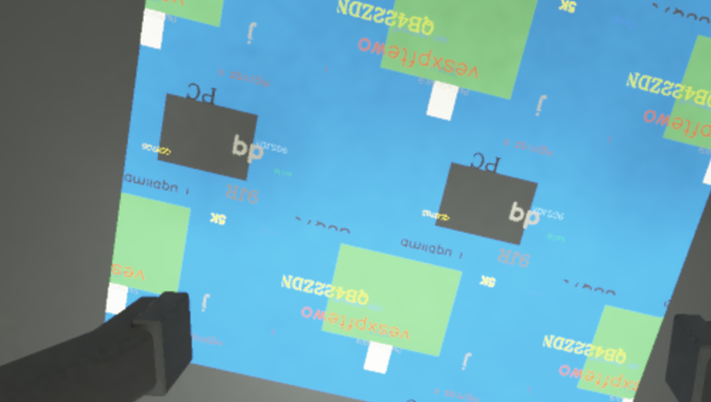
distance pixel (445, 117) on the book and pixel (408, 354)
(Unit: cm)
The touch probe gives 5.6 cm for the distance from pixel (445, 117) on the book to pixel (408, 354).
Measured in 3D, the distance from pixel (445, 117) on the book to pixel (408, 354) is 5.6 cm.
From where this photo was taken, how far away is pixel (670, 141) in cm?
The distance from the camera to pixel (670, 141) is 13.2 cm.
